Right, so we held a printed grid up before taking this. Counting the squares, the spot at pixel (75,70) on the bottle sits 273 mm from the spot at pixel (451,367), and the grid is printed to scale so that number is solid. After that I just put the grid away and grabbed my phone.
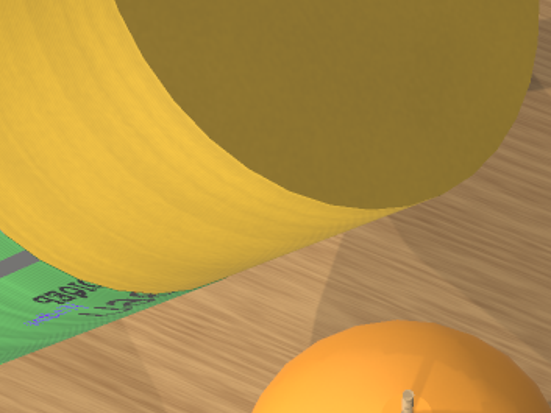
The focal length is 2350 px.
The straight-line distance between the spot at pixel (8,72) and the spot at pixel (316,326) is 340 mm.
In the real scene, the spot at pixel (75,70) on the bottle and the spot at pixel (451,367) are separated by 273 mm, point to point.
